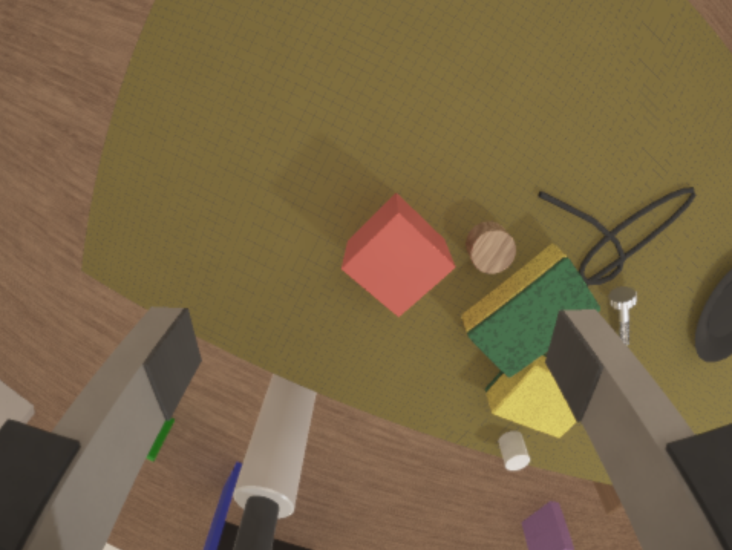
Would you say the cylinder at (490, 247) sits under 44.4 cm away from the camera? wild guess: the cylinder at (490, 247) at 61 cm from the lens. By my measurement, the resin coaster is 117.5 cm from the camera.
yes

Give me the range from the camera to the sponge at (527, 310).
approximately 31.5 cm

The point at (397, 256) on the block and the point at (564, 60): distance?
approximately 21 cm

